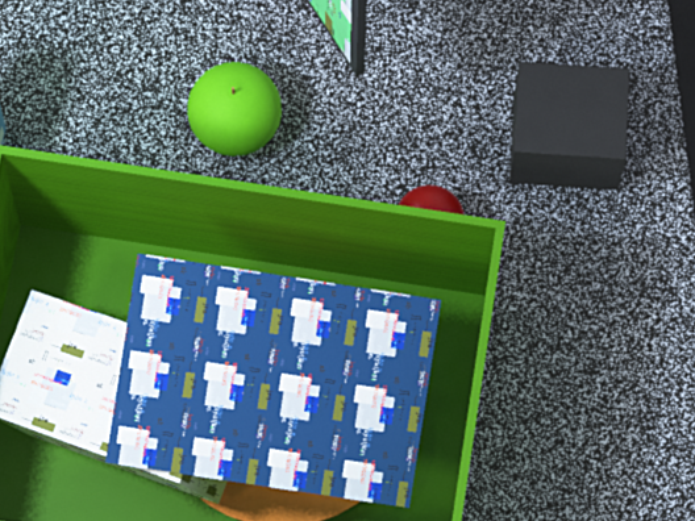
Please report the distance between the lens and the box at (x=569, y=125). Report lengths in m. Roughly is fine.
2.6 m

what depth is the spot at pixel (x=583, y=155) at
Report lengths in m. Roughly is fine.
2.6 m

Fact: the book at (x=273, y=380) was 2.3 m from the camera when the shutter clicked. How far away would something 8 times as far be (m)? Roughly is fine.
18.4 m

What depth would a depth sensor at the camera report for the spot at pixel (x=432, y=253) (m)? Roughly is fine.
2.4 m

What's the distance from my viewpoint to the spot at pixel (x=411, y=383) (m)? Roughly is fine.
2.3 m

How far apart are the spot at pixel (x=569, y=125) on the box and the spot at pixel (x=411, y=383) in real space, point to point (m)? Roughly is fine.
0.3 m

